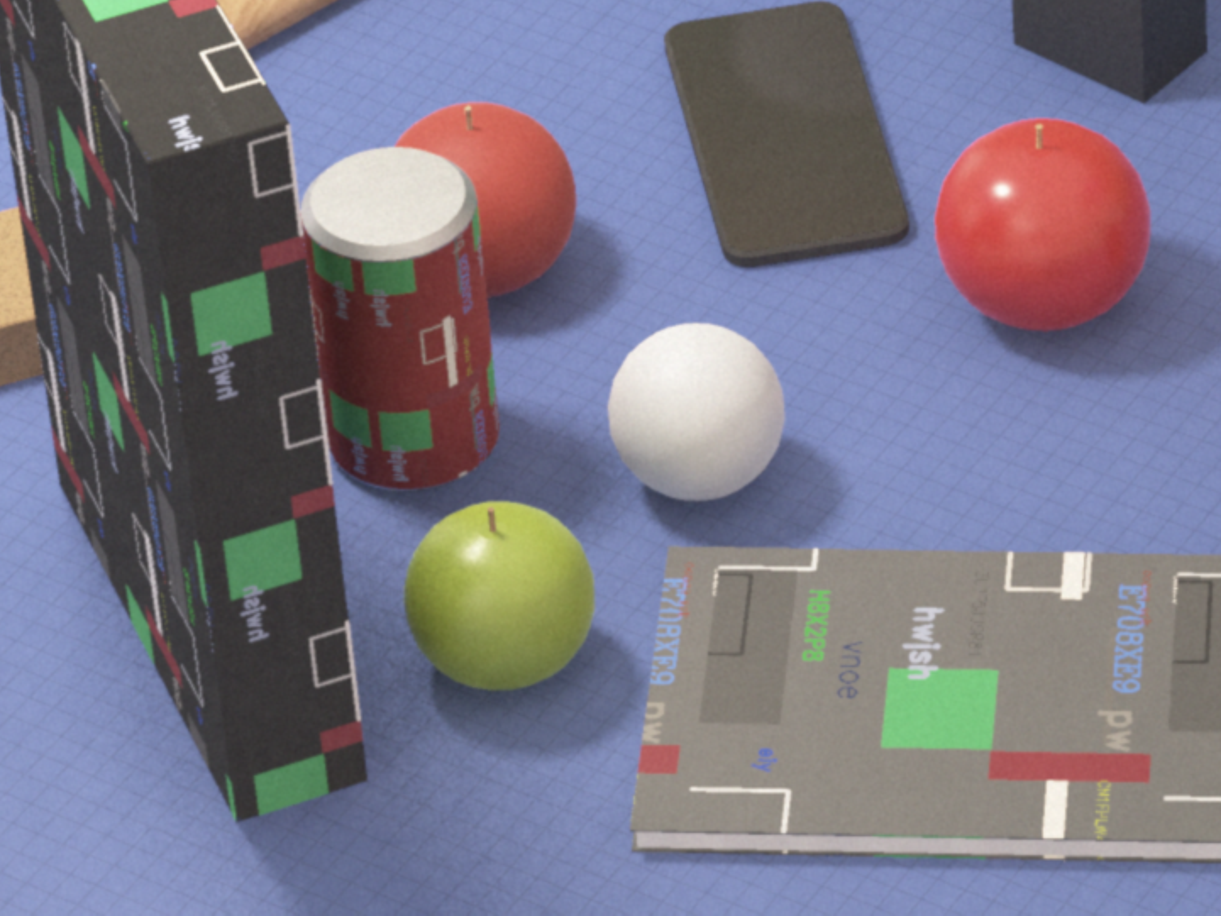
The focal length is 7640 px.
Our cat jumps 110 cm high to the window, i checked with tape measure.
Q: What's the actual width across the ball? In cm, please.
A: 7 cm
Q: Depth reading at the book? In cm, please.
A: 278 cm
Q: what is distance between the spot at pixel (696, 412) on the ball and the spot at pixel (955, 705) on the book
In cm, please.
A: 16 cm
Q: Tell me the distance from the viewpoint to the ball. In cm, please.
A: 285 cm
